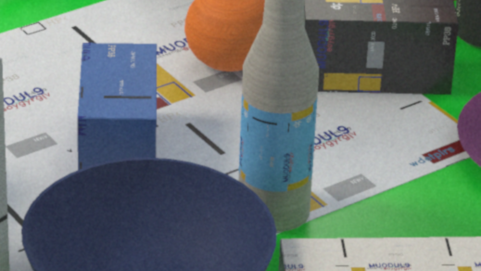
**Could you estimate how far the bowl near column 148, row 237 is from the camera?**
156 cm

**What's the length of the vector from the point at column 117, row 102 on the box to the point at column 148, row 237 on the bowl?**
12 cm

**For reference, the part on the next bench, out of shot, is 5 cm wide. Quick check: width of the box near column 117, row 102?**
6 cm

